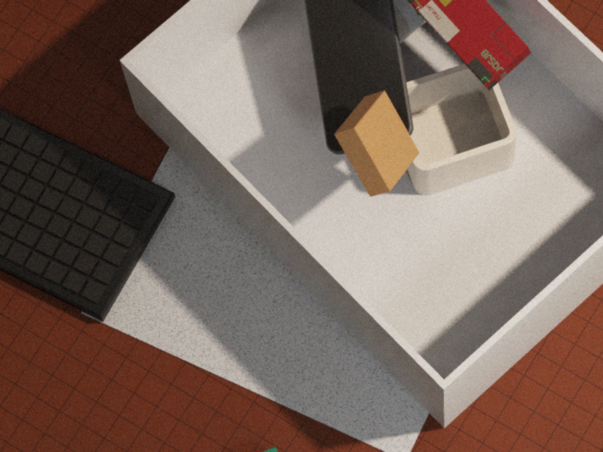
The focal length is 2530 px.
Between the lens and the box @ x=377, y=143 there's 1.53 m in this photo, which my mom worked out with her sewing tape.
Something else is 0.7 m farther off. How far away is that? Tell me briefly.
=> That would be 2.23 m.
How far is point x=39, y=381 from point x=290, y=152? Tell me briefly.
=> Between point x=39, y=381 and point x=290, y=152, the distance is 0.22 m.
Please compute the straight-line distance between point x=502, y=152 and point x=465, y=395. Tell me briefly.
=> The Euclidean distance from point x=502, y=152 to point x=465, y=395 measures 0.16 m.
